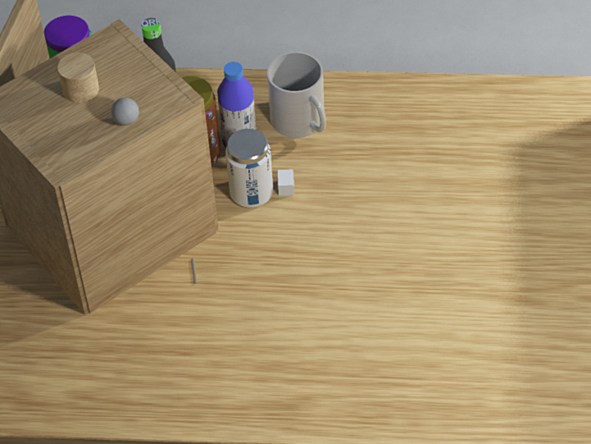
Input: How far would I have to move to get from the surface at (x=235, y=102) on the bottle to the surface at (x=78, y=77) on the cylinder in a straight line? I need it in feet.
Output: Somewhere around 1 foot.
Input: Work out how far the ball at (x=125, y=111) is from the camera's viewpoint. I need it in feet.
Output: 8 feet from the camera.
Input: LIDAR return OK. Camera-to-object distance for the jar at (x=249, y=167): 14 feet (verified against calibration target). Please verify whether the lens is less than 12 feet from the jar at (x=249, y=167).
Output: No
